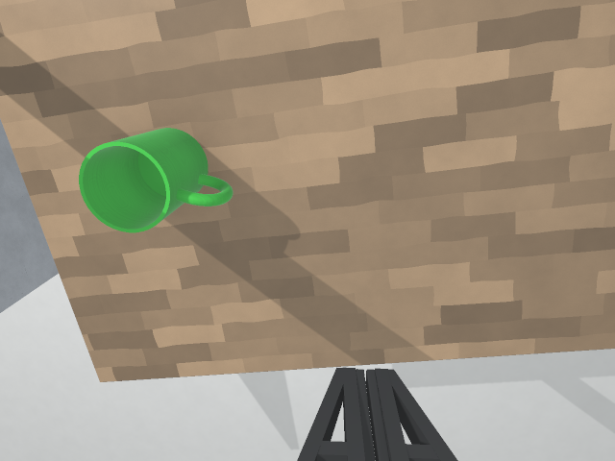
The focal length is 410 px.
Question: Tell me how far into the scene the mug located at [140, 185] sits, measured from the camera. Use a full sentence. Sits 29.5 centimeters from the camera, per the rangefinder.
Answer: The depth at the mug located at [140, 185] is 29.5 centimeters.

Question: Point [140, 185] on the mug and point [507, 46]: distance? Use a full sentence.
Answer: From point [140, 185] on the mug to point [507, 46] it is 26.5 centimeters.

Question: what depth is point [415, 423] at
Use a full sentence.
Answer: Seen from the camera, point [415, 423] lies at a depth of 6.6 centimeters.

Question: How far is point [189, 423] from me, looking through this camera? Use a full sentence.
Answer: Point [189, 423] sits 116 centimeters from the camera.

